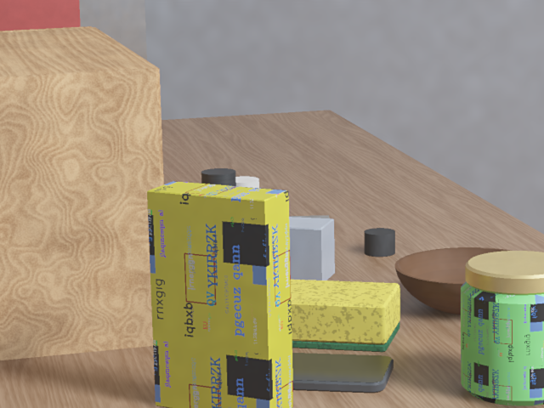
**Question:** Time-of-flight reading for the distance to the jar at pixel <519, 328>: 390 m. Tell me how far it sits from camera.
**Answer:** I think there's been a mix-up: it looks like 1.27 m, not 390 m.

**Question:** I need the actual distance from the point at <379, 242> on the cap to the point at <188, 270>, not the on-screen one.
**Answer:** 0.5 m

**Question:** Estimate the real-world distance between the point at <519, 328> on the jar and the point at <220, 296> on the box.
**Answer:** 0.22 m

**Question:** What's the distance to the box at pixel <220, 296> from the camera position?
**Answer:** 1.26 m

